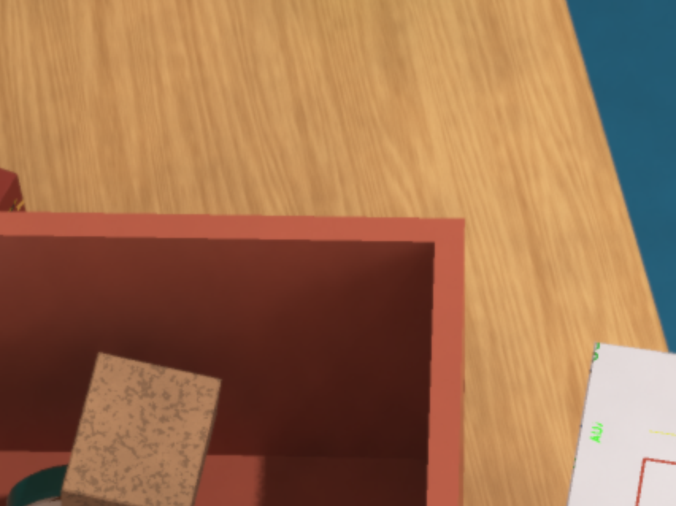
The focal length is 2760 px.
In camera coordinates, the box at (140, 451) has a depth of 42.6 inches.
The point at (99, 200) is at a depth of 51.2 inches.
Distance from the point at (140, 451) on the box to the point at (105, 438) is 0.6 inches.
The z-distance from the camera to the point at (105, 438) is 44.3 inches.
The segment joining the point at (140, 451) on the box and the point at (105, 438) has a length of 0.6 inches.
